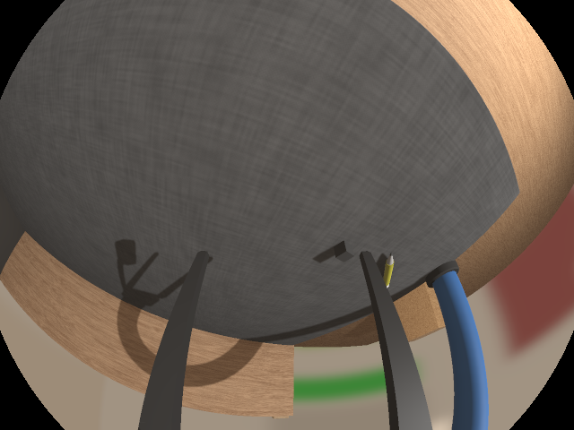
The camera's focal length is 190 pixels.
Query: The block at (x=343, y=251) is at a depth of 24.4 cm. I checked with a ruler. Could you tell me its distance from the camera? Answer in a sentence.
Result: I'll go with the given 24.4 cm.
